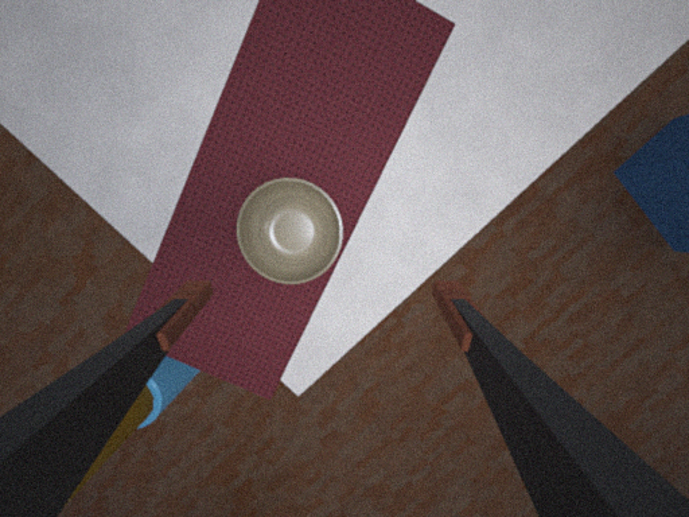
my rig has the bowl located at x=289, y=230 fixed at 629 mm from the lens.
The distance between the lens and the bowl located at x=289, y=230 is 629 mm.
